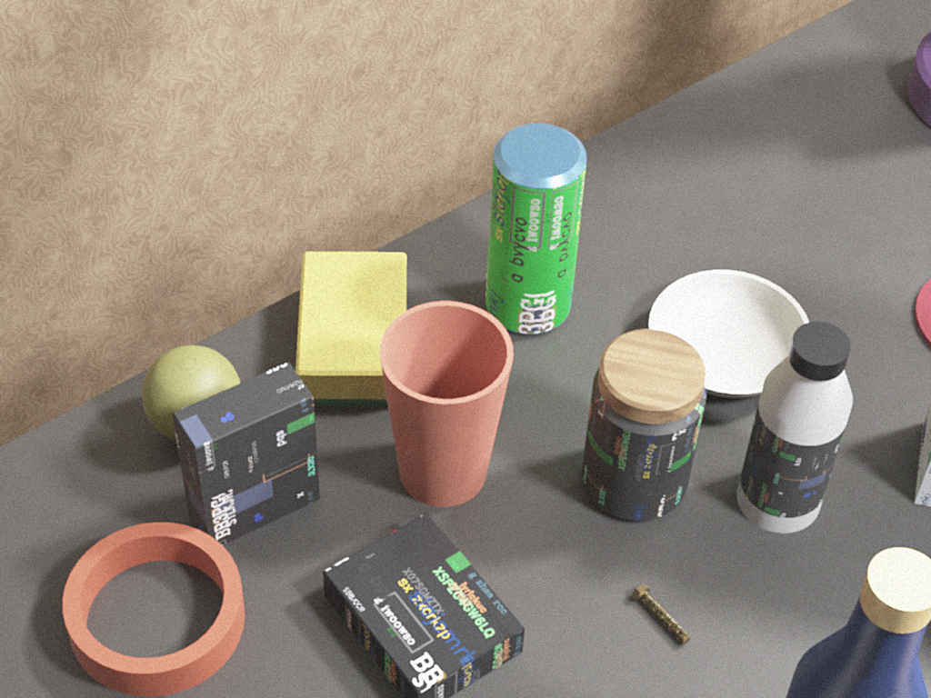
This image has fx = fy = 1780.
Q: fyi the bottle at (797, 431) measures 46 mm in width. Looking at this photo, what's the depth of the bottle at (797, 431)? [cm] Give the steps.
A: Real size = 4.6 cm, as given
Edges: (756, 416), (841, 437)
Size in the image = √((841 − 756)² + (437 − 416)²) = 88 px
Distance from the camera = focal length × real size / size in the image = 1780 × 4.6 / 88 = 93.0 cm
